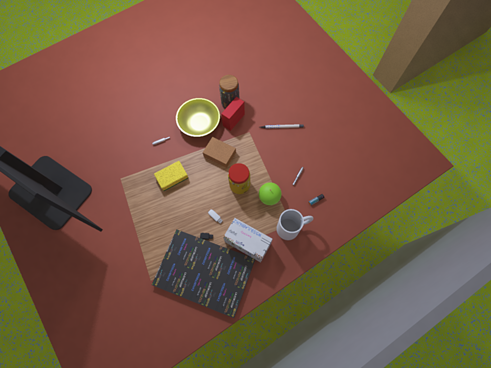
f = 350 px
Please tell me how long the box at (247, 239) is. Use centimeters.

My estimate is 12.2 centimetres.

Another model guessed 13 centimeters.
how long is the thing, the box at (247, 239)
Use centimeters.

Looks like 12.2 centimetres.

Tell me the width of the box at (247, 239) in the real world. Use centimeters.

About 7 centimetres.

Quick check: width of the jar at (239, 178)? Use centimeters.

About 6.1 centimetres.

